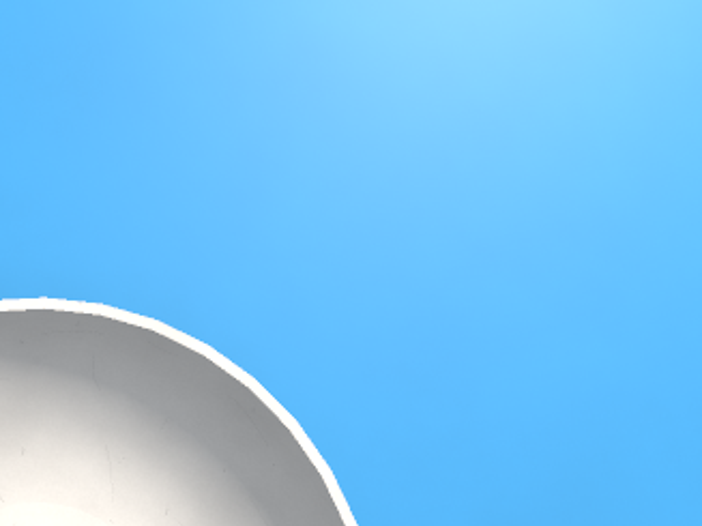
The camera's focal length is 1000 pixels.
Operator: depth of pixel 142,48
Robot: Around 33 cm
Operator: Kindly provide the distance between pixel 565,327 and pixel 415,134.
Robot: Around 8.1 cm
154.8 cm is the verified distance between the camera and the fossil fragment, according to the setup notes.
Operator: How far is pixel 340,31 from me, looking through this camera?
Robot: Around 35.3 cm
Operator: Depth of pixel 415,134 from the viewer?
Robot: Around 35.1 cm
